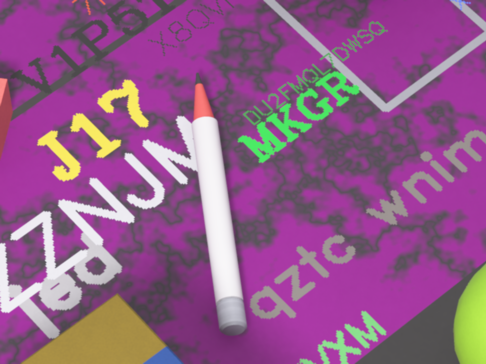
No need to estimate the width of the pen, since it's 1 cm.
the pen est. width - 1 cm
